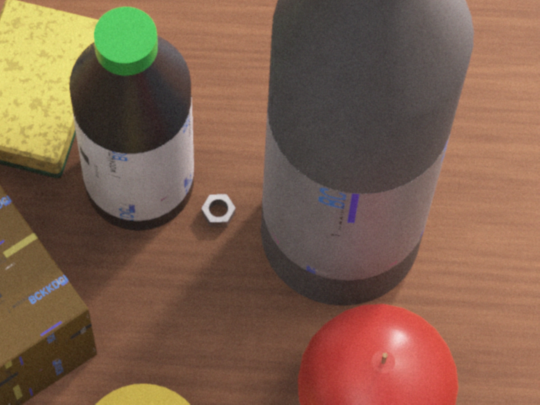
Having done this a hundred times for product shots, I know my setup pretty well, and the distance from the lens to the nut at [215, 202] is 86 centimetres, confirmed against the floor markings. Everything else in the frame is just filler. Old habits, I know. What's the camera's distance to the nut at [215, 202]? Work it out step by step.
Distance: about 86.0 cm (as stated)
No estimate is needed, so the answer is 86.0 cm.
